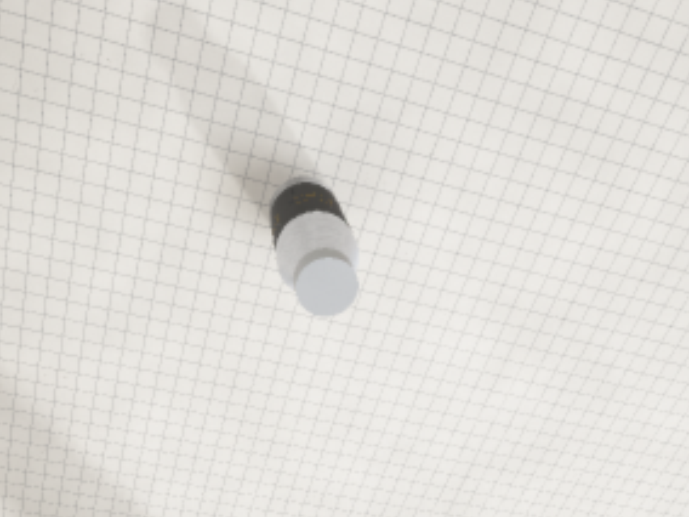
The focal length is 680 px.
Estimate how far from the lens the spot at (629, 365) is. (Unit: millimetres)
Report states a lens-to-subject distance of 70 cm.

700 millimetres

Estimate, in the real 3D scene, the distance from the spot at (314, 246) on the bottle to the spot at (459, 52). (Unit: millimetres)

218 millimetres

